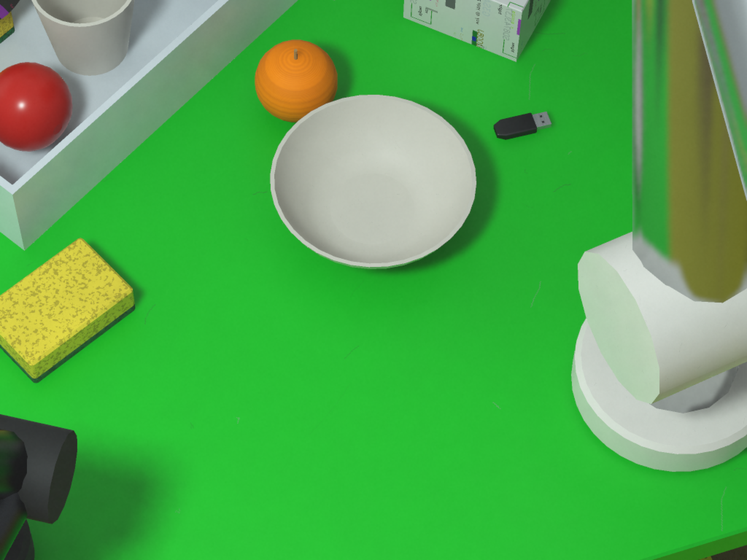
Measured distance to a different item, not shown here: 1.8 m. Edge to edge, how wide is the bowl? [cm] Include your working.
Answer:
Distance ≈ 167.4 cm
Edge pixels: (271, 181), (475, 181)
Size in pixels = 475 - 271 = 204 px
Focal length ≈ 2320 px
Physical size = distance × size in pixels / focal length = 167.4 × 204 / 2320 = 14.7 cm
